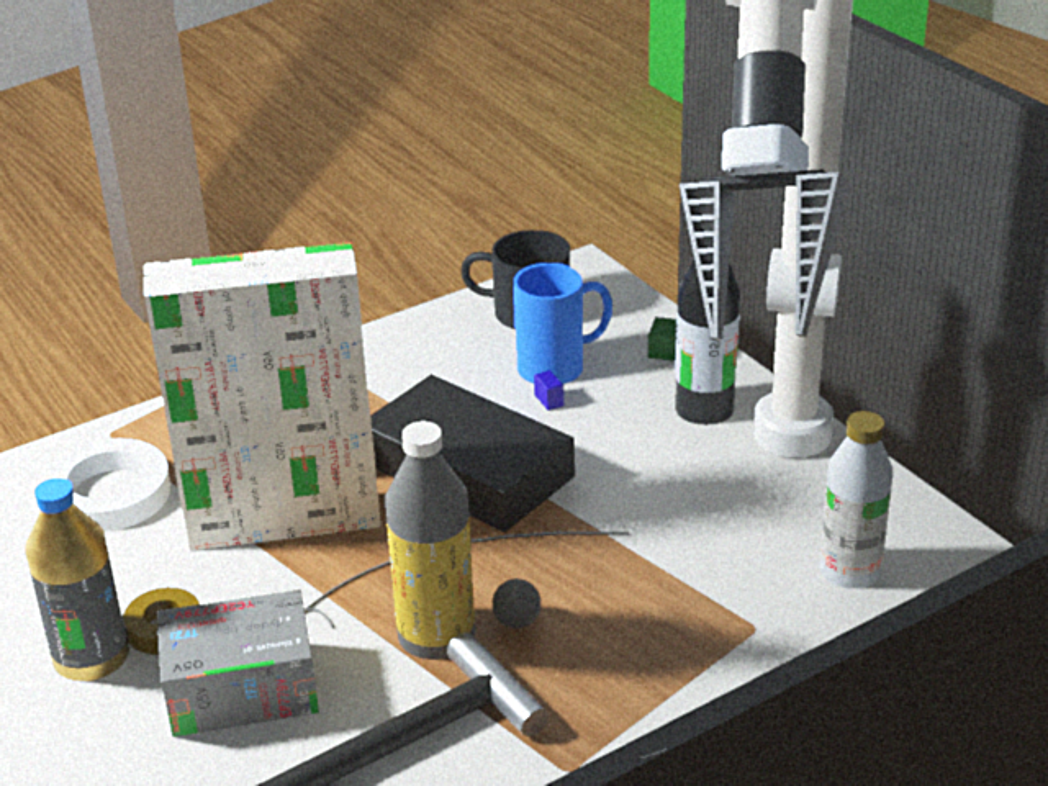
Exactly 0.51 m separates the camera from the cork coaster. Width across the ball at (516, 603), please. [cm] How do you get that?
Depth ≈ 149.3 cm
Opposite edges: (499, 586), (533, 619)
Size in pixels = √((533 − 499)² + (619 − 586)²) = 47 px
Focal length ≈ 1760 px
Real size = depth × size in pixels / focal length = 149.3 × 47 / 1760 = 4.0 cm
